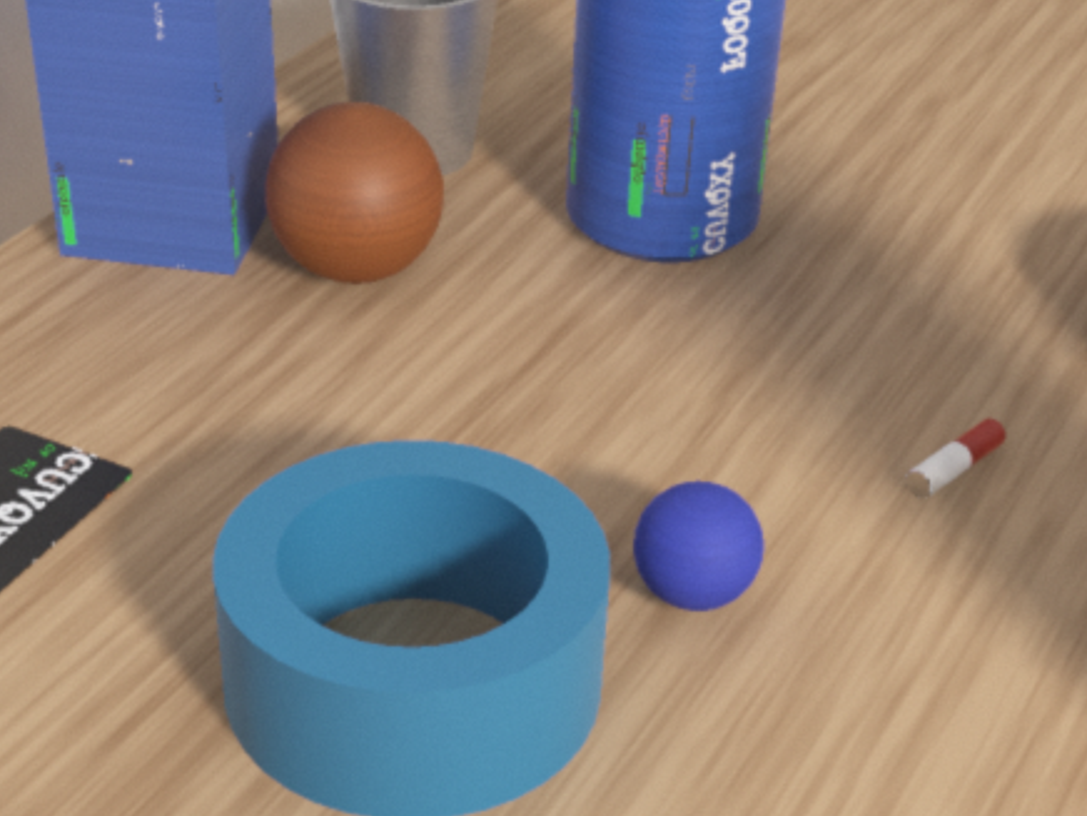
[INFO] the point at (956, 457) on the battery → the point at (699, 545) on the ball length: 124 mm
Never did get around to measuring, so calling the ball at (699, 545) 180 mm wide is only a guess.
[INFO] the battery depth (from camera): 656 mm
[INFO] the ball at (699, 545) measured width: 38 mm
